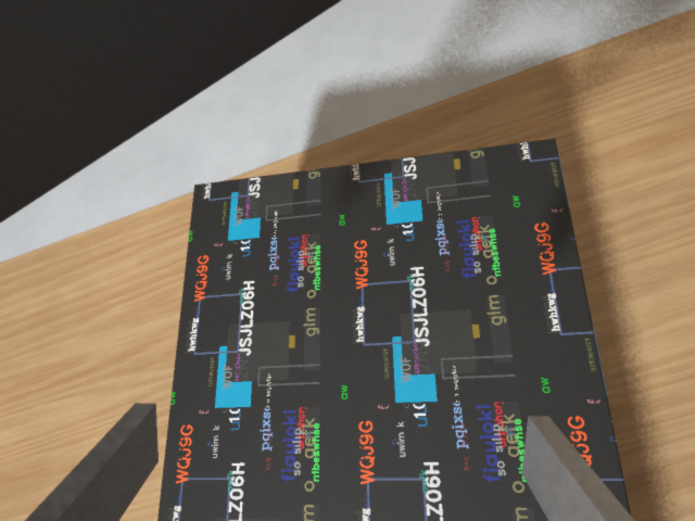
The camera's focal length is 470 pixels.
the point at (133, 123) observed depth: 0.583 meters
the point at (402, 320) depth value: 0.161 meters
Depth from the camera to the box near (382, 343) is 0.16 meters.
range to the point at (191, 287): 0.183 meters
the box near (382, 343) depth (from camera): 0.16 meters
